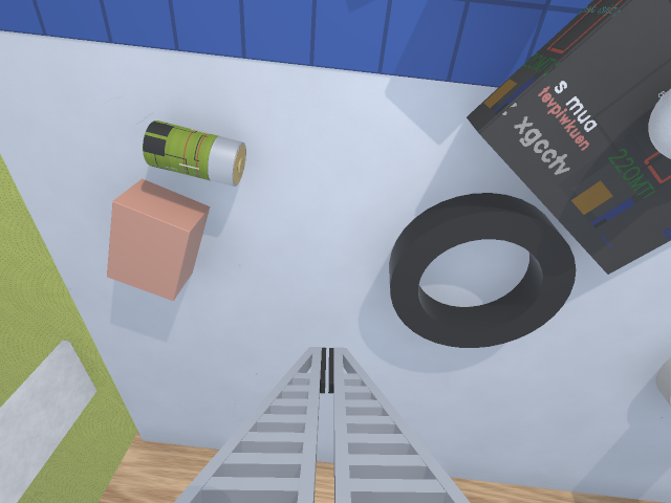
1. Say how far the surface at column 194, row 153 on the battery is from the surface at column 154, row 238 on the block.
6.2 cm
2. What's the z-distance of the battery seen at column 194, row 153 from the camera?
19.7 cm
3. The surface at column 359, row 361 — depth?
32 cm
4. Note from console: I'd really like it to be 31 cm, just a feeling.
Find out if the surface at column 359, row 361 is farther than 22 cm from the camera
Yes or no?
Yes
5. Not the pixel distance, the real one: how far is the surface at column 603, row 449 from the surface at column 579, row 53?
38.8 cm
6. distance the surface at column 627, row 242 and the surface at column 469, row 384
18.1 cm
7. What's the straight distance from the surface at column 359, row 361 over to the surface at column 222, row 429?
20.1 cm
